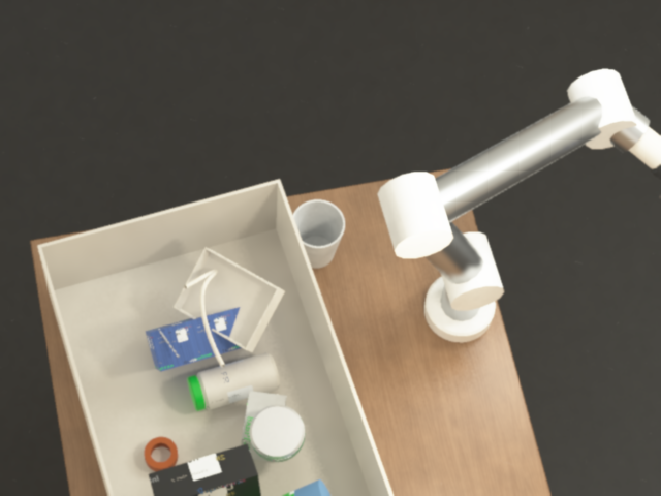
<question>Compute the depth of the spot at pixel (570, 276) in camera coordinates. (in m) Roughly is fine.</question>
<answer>3.9 m</answer>
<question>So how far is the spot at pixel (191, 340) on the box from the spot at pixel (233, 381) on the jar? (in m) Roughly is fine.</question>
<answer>0.1 m</answer>
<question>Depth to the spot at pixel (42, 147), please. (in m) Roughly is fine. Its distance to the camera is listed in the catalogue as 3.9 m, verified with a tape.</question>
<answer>3.9 m</answer>
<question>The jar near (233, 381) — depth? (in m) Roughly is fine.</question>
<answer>2.8 m</answer>
